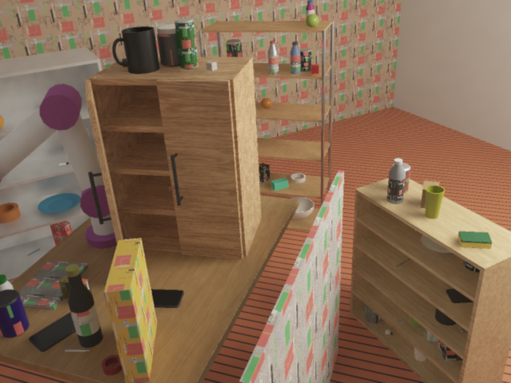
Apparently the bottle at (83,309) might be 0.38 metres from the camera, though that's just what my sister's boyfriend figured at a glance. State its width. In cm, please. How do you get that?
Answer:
Distance ≈ 124.9 cm
Opposite edges: (69, 308), (93, 302)
Size in the image = √((93 - 69)² + (308 - 302)²) = 25 px
Focal length ≈ 510 px
True size = distance · size in the image / focal length = 124.9 · 25 / 510 = 6.1 cm
